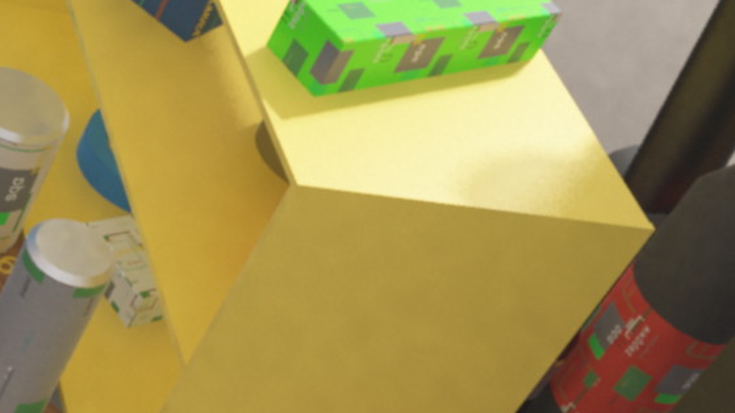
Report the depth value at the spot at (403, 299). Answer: about 33 in
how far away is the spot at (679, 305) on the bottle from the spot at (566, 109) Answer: about 7.7 in
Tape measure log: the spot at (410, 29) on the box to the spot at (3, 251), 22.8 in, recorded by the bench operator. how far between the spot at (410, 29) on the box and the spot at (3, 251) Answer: 22.8 in
